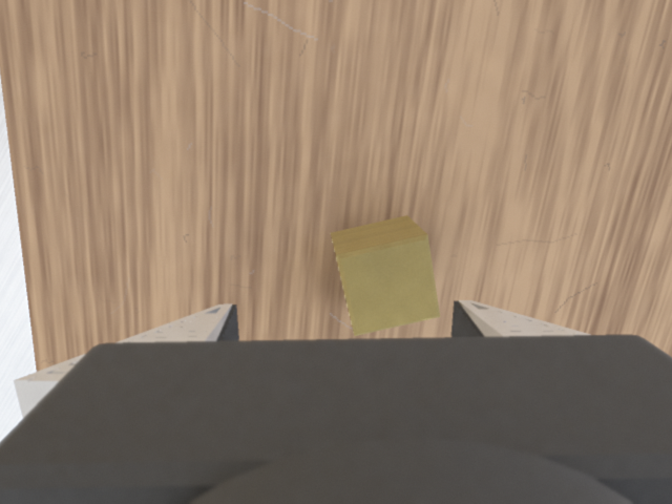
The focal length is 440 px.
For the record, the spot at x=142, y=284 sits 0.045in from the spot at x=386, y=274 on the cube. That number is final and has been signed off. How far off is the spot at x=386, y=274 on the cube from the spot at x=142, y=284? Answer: 0.045in can't be right. It looks like about 3.5in.
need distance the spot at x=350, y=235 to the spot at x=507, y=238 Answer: 2.4in
